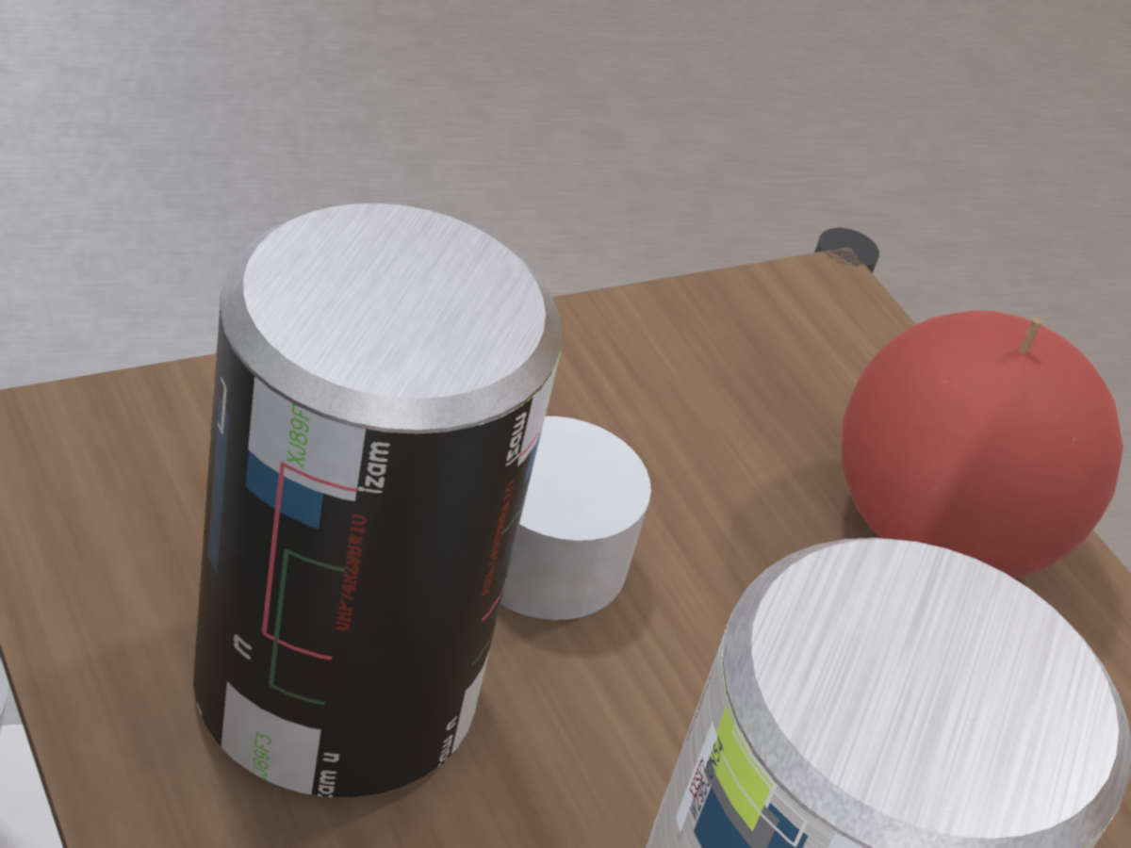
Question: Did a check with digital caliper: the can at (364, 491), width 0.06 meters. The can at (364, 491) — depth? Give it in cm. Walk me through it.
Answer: Actual size ≈ 6.0 cm (given)
Edge pixels: (206, 490), (521, 513)
Size in the image = √((521 - 206)² + (513 - 490)²) = 316 px
Focal length ≈ 1830 px
Distance from the camera = focal length · actual size / size in the image = 1830 · 6.0 / 316 = 34.7 cm
